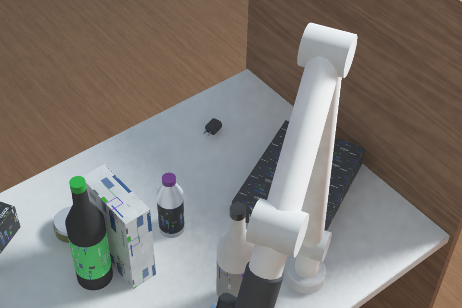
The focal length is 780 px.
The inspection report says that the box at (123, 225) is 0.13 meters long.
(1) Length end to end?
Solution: 0.13 meters, as you mentioned.
